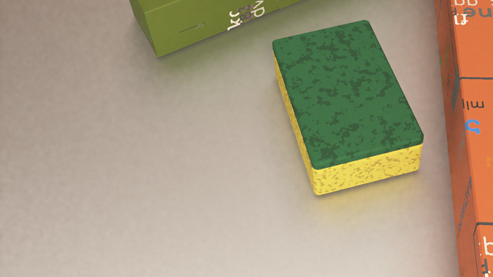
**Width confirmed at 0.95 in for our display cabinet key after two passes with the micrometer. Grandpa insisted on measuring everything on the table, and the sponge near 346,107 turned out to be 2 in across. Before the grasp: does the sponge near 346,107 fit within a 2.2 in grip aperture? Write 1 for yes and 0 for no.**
1

